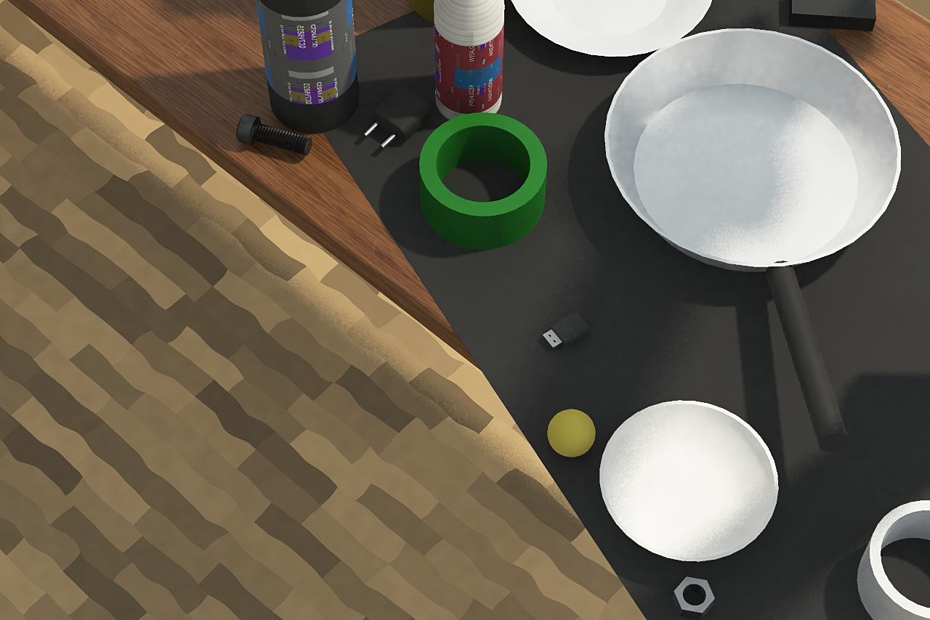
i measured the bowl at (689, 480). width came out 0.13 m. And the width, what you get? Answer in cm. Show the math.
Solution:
Actual span = 13.0 cm (given)
There's nothing to calculate: the width is 13.0 cm.
